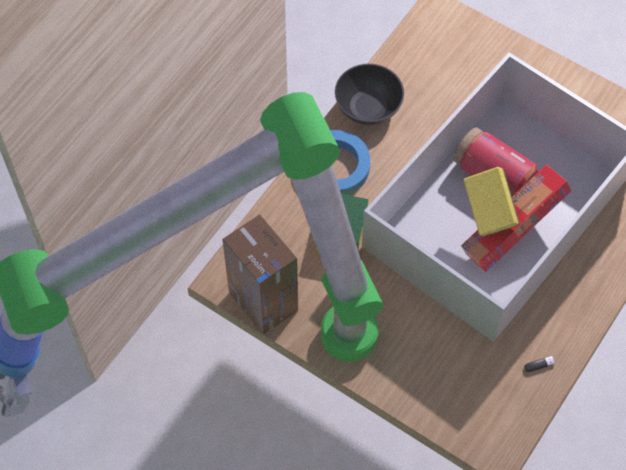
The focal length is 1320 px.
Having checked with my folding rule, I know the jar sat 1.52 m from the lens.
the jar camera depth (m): 1.52
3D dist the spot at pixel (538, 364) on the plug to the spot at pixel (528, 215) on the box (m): 0.17
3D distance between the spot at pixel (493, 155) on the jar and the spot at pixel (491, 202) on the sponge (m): 0.08
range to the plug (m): 1.45
